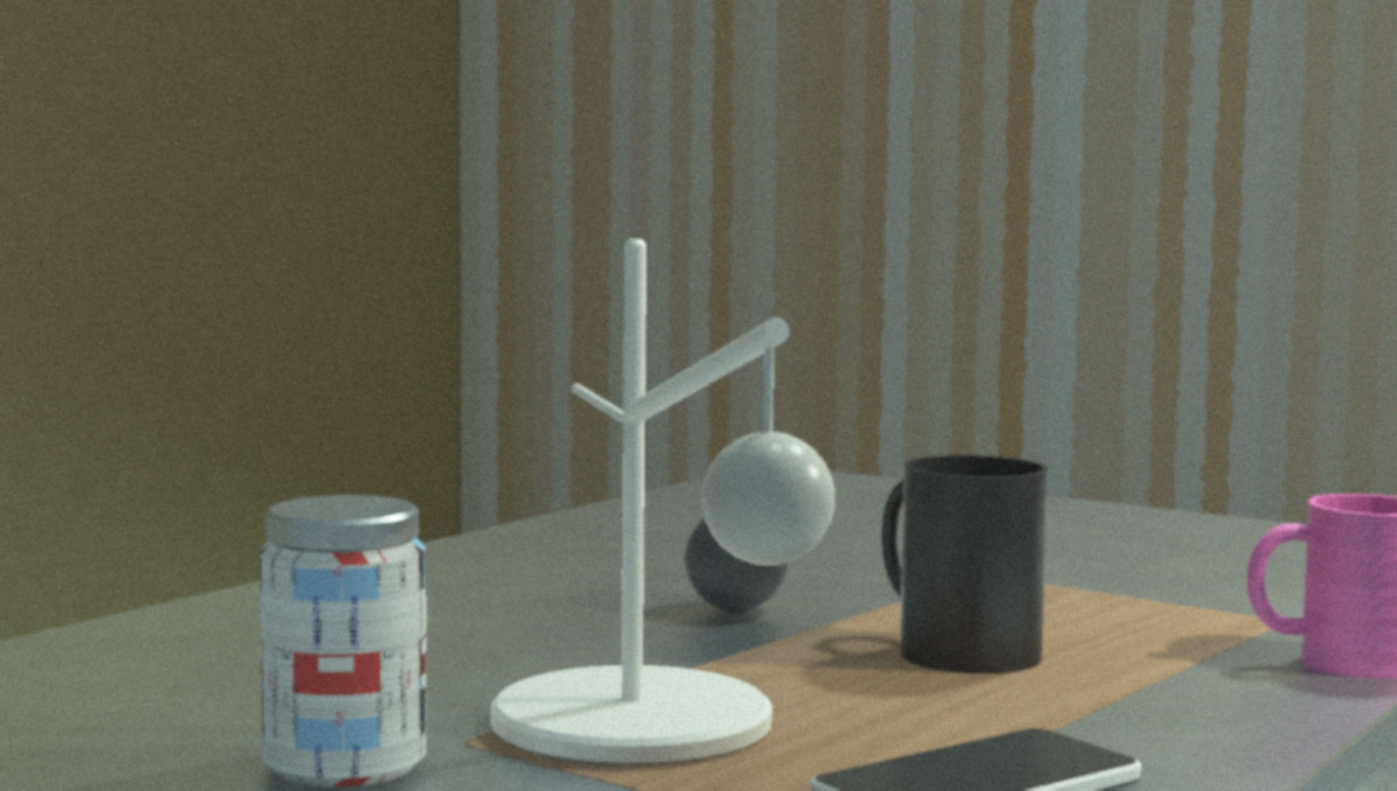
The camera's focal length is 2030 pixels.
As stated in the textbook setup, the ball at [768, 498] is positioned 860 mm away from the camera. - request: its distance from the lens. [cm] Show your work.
Depth ≈ 86.0 cm (given)
No estimate is needed, so the answer is 86.0 cm.
